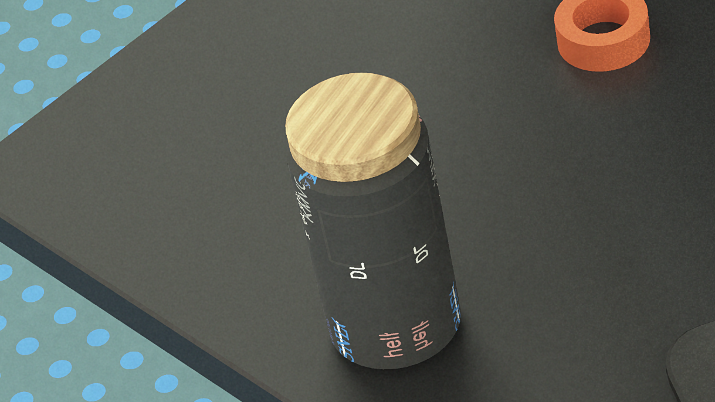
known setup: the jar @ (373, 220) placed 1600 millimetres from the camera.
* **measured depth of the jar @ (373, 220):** 1600 millimetres
